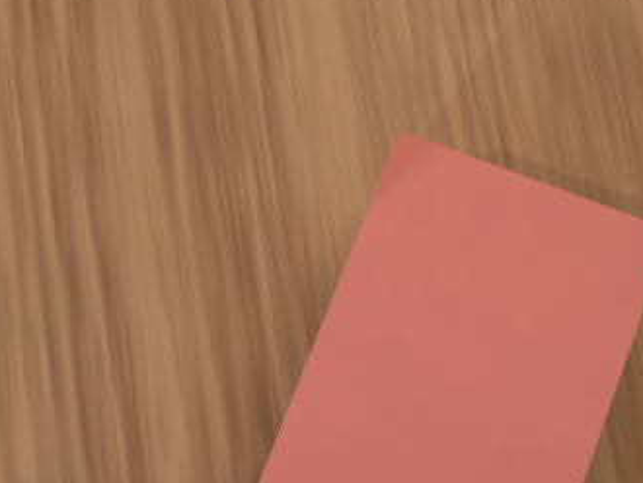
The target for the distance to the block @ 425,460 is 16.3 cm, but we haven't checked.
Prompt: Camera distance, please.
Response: The range from the camera to the block @ 425,460 is 17.8 cm.

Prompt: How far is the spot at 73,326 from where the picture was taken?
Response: The distance from the camera to the spot at 73,326 is 22.2 cm.

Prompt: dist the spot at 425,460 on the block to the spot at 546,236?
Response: A straight line from the spot at 425,460 on the block to the spot at 546,236 would be 4.5 cm long.

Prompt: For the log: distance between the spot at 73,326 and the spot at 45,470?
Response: The segment joining the spot at 73,326 and the spot at 45,470 has a length of 3.2 cm.

